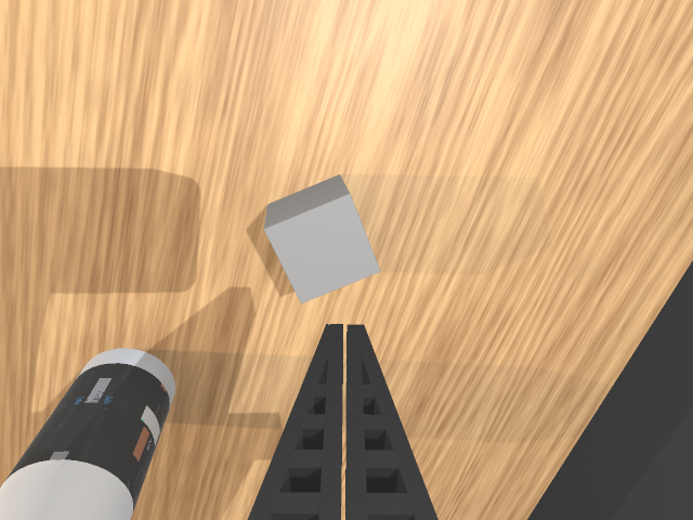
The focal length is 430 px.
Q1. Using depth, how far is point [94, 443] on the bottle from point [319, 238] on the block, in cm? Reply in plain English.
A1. Roughly 13.9 cm in a straight line.

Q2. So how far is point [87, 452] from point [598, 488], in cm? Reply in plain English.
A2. I get 55.4 cm.

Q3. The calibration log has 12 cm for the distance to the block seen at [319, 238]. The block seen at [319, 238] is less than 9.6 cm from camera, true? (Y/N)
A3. N

